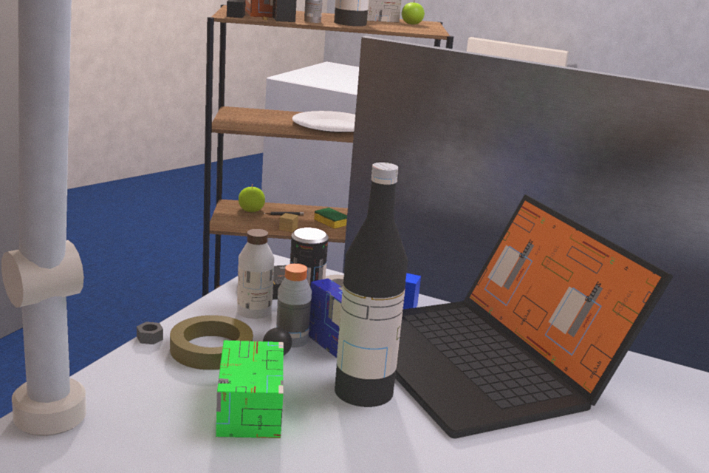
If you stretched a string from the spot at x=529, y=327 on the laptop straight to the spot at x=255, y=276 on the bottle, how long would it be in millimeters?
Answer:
398 mm.
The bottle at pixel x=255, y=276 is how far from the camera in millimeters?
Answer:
1267 mm.
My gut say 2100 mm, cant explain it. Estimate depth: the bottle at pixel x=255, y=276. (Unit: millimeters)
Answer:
1267 mm.
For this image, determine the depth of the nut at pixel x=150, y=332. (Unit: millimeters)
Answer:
1191 mm.
